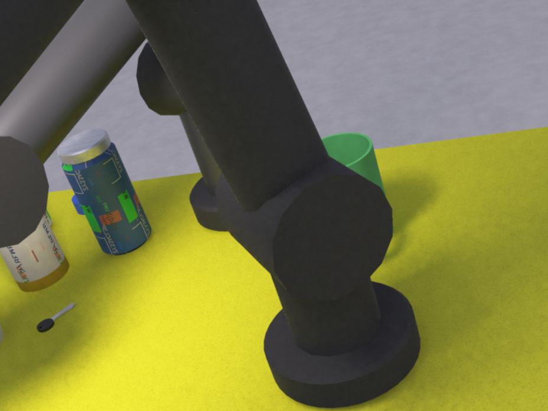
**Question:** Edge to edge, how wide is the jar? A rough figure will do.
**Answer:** roughly 6 cm

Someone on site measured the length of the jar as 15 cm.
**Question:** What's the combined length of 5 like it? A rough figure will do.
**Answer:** 75 cm

